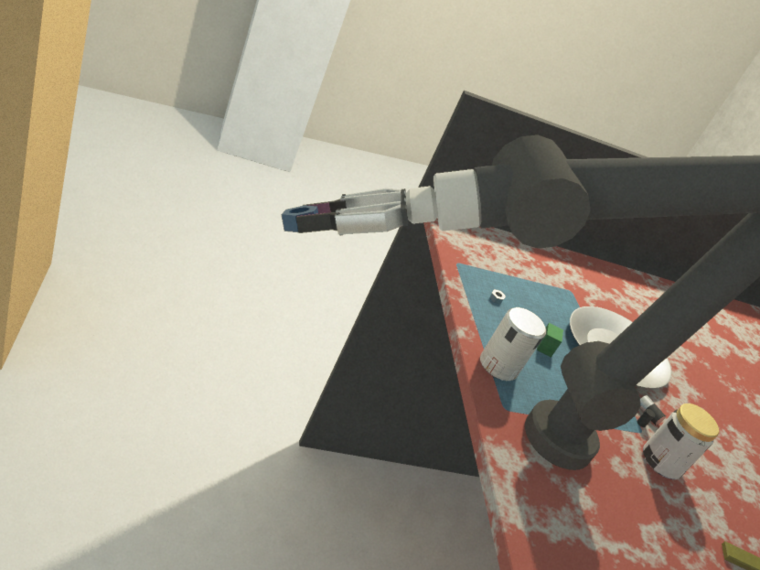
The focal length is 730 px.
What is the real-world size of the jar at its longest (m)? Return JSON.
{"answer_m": 0.128}
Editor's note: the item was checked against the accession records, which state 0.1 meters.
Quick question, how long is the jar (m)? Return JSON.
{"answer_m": 0.1}
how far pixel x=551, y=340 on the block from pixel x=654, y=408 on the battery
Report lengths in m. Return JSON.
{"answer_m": 0.173}
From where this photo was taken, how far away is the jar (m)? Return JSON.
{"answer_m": 0.915}
